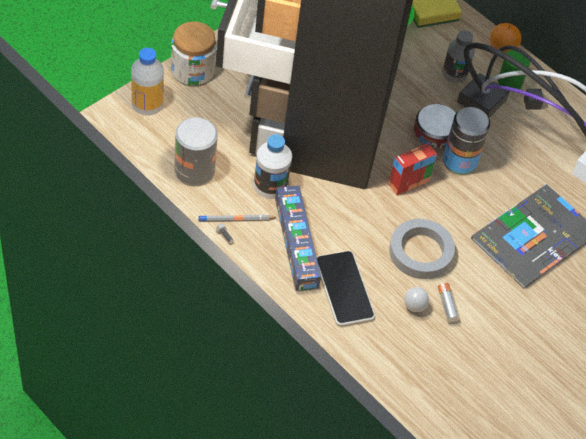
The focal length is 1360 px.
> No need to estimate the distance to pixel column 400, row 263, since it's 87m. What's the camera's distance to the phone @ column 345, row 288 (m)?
2.34m
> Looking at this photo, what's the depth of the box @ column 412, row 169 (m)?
2.43m
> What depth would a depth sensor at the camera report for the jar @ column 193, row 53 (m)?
2.51m
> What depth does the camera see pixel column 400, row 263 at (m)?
87m can't be right. It looks like about 2.37m.
